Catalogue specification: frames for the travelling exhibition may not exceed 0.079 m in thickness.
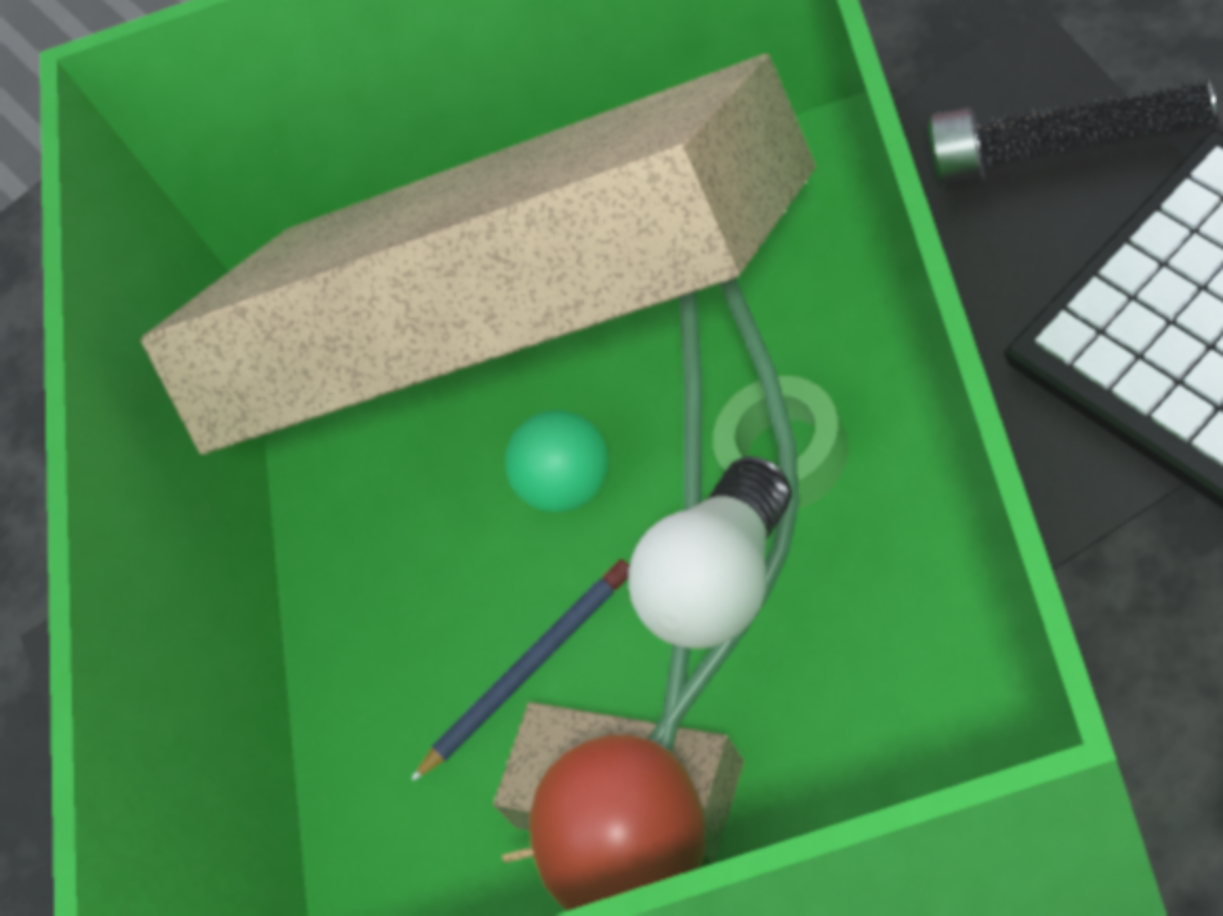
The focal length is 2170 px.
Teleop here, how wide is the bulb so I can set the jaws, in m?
0.039
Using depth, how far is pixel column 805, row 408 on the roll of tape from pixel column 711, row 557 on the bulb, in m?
0.148
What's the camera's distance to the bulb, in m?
0.7
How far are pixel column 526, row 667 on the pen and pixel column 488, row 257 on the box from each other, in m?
0.179
